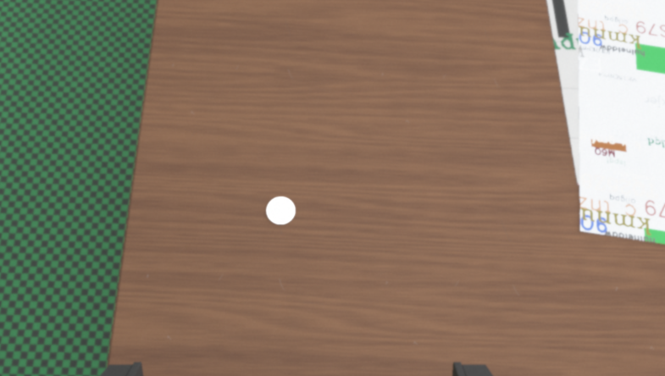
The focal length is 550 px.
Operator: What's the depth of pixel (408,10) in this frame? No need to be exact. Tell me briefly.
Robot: Somewhere near 47 cm.
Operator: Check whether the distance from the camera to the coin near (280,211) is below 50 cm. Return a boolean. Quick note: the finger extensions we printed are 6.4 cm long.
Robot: true
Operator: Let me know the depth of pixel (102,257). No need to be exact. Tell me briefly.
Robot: Depth: 102 cm.
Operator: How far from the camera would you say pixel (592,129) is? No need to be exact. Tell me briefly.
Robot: Roughly 45 cm from the viewpoint.
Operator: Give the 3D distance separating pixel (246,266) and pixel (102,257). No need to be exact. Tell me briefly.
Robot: Roughly 74 cm in a straight line.
